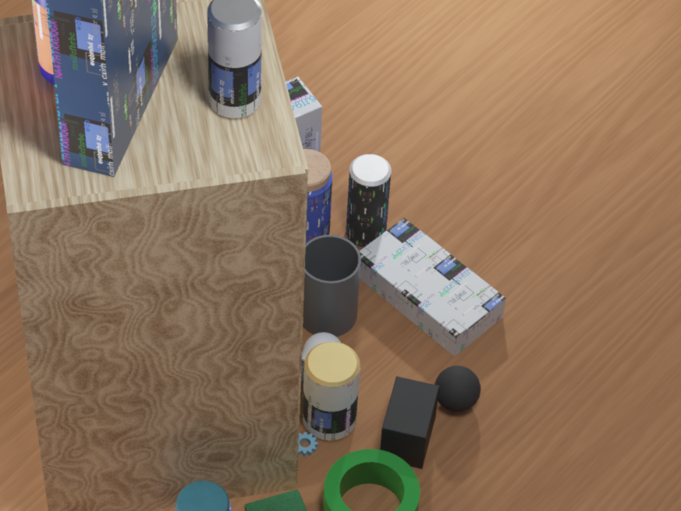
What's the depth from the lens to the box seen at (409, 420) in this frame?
2.5 m
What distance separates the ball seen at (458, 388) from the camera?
2.55 m
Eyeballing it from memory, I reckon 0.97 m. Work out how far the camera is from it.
2.55 m
